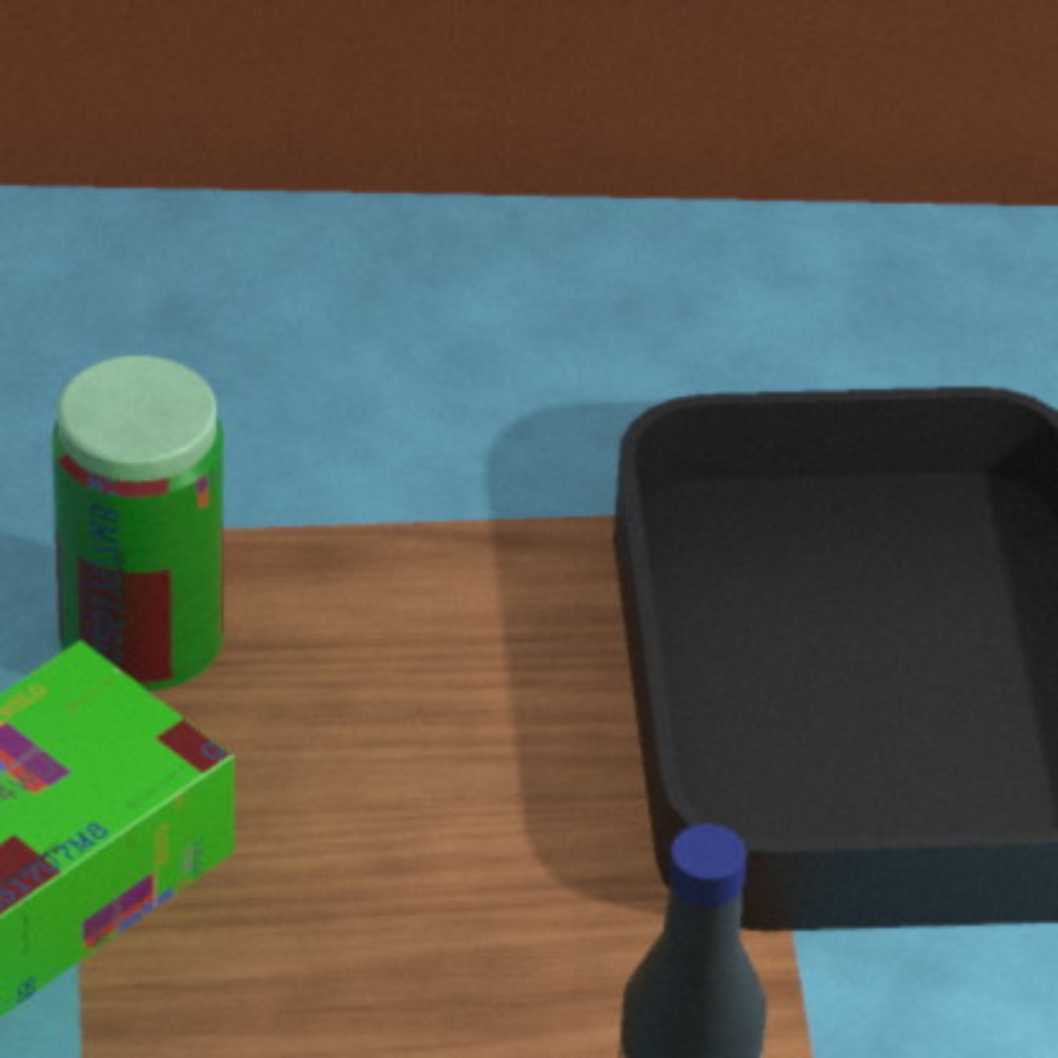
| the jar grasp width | 8 cm. |
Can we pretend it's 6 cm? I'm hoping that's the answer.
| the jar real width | 8 cm. |
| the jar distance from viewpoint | 239 cm. |
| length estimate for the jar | 16 cm. |
